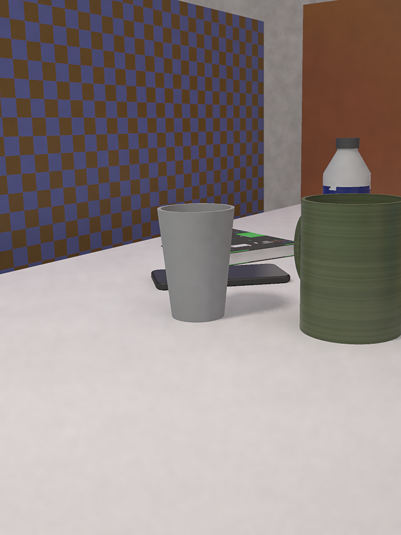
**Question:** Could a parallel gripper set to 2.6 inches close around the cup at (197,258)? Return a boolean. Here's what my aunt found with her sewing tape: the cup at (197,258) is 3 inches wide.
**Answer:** false

